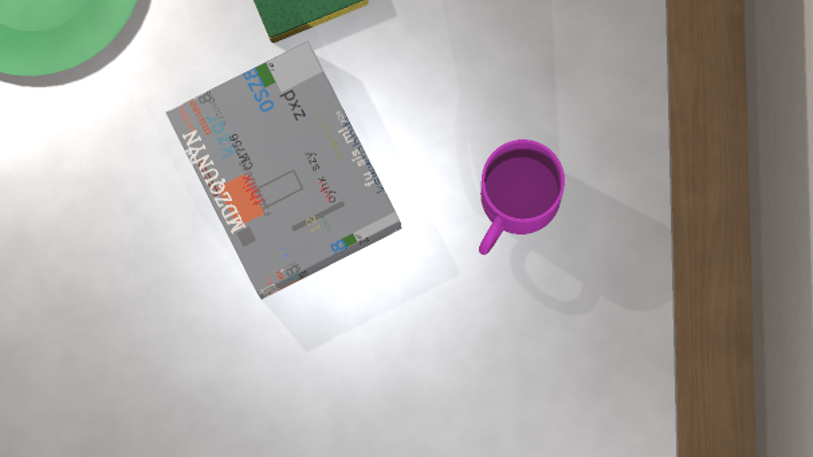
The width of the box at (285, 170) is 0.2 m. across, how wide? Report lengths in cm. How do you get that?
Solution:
Real size = 20.0 cm (your figure)
There's nothing to calculate: the width is 20.0 cm.
